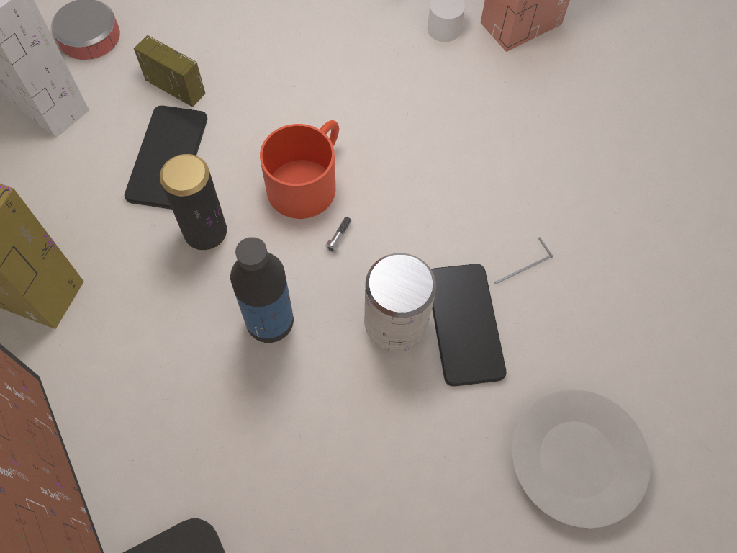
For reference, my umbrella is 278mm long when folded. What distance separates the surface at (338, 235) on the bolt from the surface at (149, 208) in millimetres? The distance is about 241mm.
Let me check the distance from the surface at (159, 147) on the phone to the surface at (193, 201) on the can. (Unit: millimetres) My estimate is 196mm.
